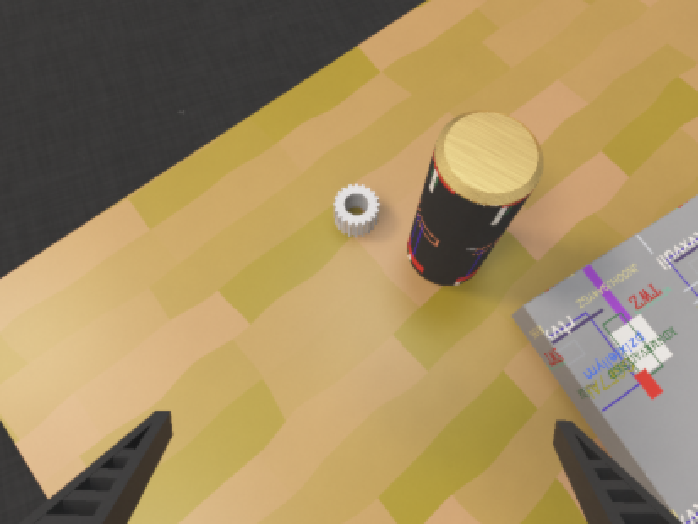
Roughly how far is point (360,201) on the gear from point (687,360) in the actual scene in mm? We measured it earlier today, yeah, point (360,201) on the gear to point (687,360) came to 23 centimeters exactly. 230 mm
